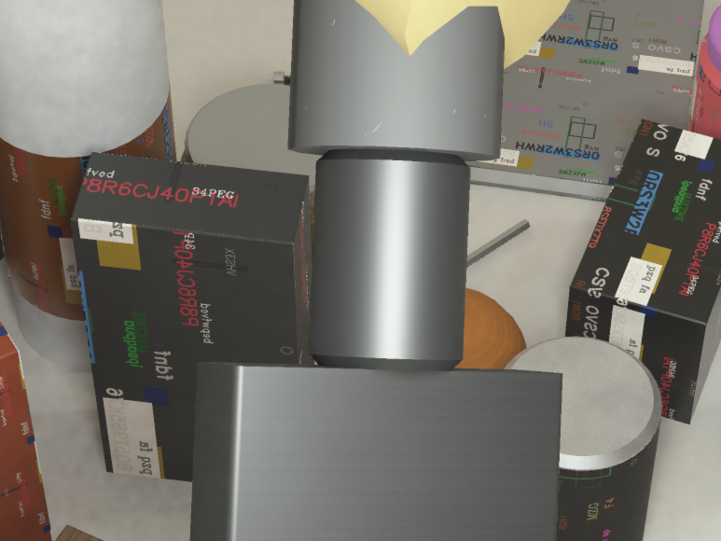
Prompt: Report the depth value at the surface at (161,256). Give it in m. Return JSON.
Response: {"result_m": 1.013}

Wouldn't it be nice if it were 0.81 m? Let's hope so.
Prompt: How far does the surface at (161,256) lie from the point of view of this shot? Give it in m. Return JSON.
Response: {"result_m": 1.013}

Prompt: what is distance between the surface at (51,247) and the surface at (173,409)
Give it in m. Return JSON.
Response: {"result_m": 0.097}

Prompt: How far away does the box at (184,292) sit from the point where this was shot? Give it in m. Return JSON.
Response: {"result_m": 1.028}

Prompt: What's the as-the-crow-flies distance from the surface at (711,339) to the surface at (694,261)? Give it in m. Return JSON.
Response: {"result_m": 0.044}

